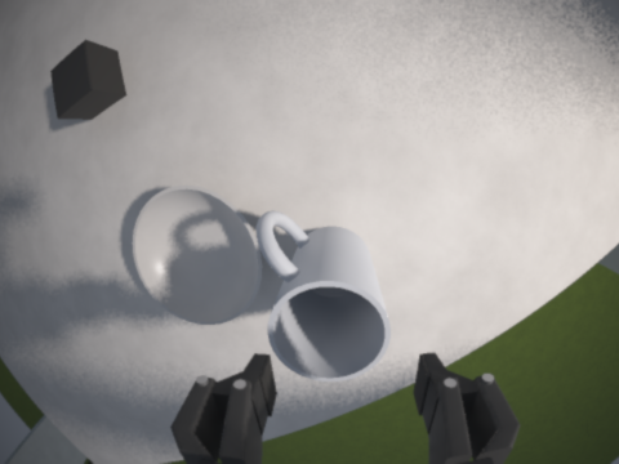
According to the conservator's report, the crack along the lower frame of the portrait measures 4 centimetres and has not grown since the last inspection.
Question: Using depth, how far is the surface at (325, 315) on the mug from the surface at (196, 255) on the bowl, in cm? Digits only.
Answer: 12.6

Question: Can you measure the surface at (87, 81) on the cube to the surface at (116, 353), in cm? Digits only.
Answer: 30.6

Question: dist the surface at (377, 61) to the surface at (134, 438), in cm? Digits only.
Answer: 60.2

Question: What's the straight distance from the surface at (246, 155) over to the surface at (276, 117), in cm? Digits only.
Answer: 3.8

